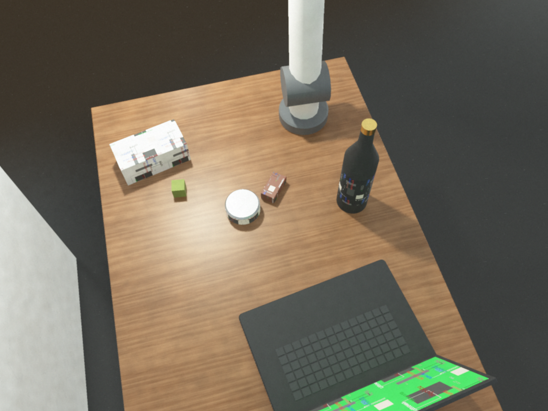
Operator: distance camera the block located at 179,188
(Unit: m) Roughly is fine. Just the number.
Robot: 1.3
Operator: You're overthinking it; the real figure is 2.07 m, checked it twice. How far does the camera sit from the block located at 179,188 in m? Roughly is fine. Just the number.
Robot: 2.07
